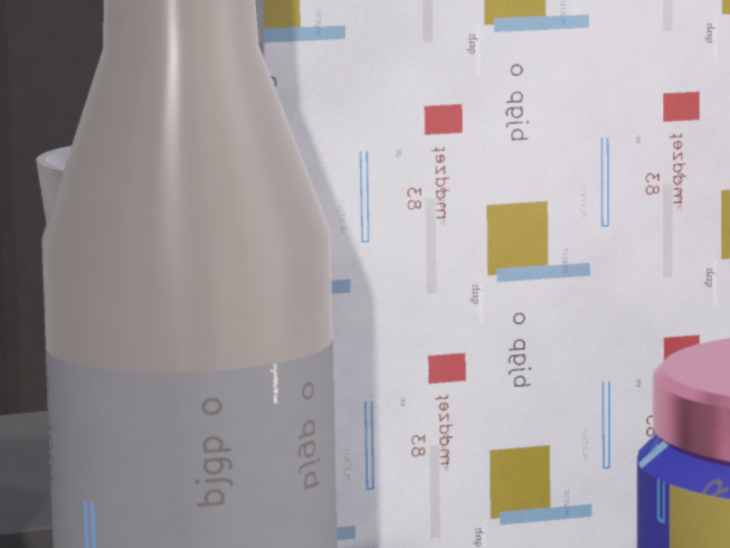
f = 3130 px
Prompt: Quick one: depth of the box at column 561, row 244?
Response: 719 millimeters.

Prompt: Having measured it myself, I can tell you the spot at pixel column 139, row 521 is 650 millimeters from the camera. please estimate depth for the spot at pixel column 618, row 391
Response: 744 millimeters.

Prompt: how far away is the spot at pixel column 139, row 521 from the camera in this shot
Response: 650 millimeters.

